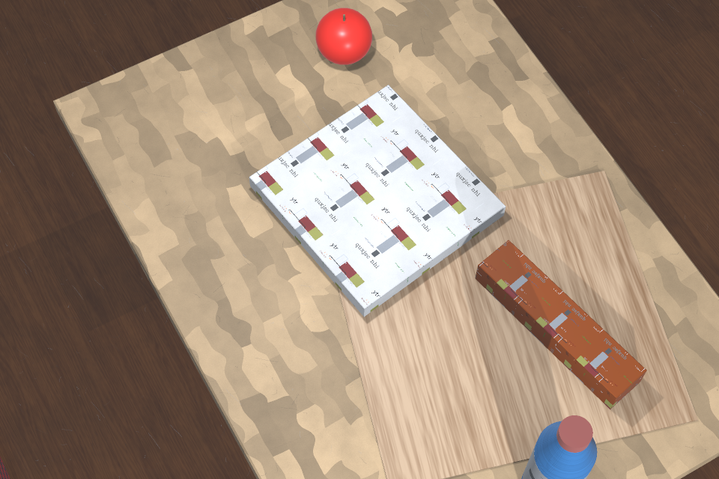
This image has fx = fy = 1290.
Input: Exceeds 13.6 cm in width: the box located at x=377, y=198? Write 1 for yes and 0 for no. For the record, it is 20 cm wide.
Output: 1
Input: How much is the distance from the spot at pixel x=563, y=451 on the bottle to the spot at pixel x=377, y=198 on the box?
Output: About 38.1 cm
